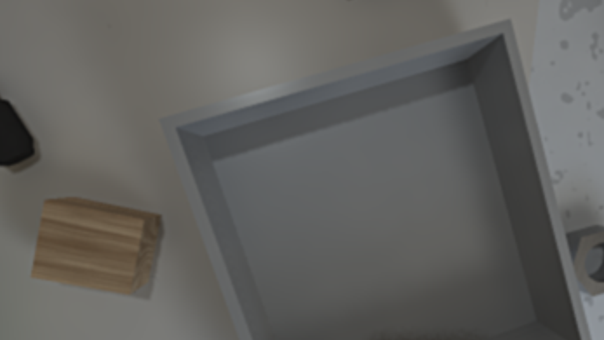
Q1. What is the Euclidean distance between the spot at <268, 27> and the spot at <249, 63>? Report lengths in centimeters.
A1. About 2 cm

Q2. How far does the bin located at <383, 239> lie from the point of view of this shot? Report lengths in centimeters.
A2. About 24.7 cm

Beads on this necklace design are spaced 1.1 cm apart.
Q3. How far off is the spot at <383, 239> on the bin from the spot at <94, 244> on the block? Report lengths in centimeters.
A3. About 12.9 cm

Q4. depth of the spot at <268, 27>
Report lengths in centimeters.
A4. About 25.1 cm

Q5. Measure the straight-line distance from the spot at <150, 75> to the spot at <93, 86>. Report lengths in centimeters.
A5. About 2.6 cm

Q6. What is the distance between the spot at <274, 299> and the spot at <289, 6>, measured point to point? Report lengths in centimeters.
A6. About 14.1 cm

